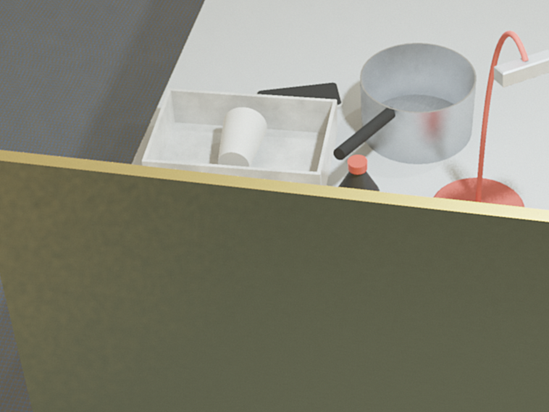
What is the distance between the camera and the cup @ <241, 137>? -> 2.47 meters
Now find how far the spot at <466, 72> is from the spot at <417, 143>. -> 0.17 meters
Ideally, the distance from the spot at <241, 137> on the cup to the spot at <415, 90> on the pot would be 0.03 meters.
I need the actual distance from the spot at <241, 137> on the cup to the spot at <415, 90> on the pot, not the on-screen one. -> 0.37 meters
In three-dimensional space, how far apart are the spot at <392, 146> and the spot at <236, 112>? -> 0.27 meters
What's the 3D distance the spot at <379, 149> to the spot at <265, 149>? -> 0.2 meters
